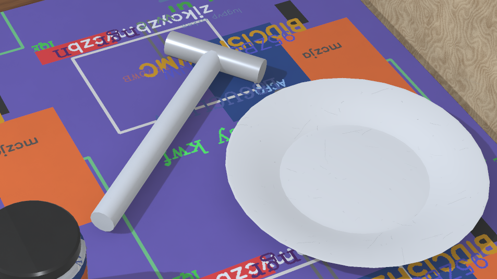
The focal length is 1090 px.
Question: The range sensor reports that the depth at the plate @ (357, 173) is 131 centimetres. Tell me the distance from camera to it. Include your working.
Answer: Depth ≈ 131.0 cm (given)
So the depth is 131.0 cm.
